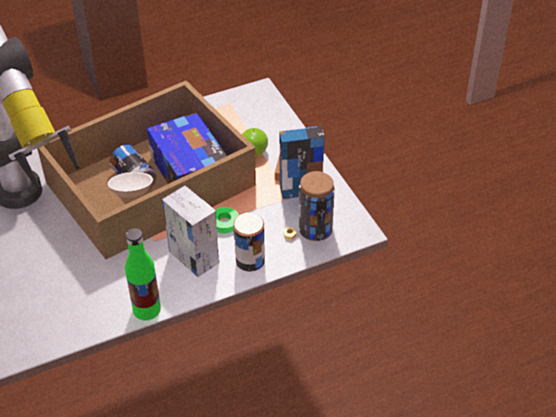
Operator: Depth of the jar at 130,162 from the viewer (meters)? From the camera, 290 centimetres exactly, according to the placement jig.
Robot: That's 2.9 metres.
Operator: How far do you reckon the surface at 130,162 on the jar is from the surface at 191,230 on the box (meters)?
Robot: Straight line: 0.44 metres.
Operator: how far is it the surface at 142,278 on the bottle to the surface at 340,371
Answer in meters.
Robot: 1.51 metres
